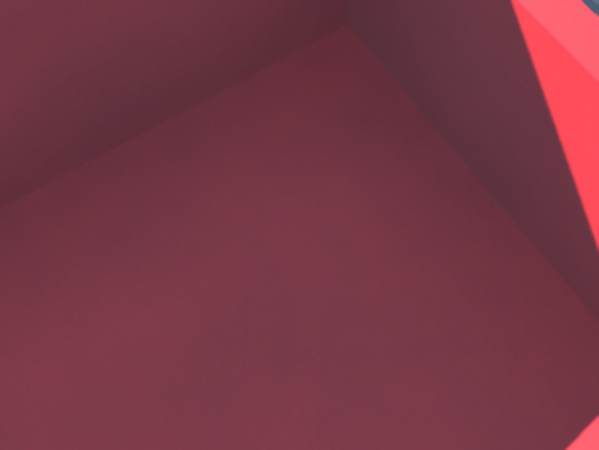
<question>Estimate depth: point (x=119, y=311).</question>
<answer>That's 0.176 m.</answer>
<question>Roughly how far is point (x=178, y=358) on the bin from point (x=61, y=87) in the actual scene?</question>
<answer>Looks like 0.057 m.</answer>
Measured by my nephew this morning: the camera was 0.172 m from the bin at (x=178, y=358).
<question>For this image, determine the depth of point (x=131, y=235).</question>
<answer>Depth: 0.184 m.</answer>
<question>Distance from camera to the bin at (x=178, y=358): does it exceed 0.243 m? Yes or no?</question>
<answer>No.</answer>
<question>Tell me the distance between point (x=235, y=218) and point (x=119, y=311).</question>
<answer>It comes to 0.03 m.</answer>
